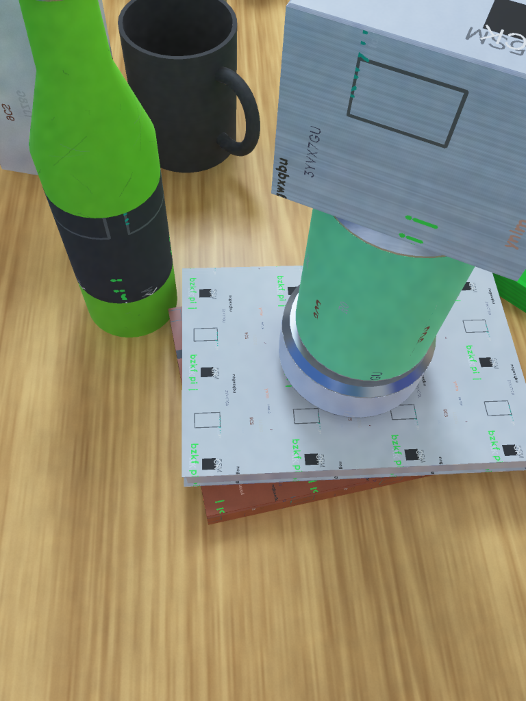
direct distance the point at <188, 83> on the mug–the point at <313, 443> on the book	25 cm.
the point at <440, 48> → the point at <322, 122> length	4 cm.
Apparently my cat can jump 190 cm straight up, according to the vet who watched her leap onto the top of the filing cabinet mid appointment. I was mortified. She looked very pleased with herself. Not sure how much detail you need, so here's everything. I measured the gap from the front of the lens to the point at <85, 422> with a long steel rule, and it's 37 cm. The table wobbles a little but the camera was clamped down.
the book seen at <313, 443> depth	34 cm.
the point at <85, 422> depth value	37 cm.
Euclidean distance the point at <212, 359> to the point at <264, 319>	4 cm.
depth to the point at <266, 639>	32 cm.
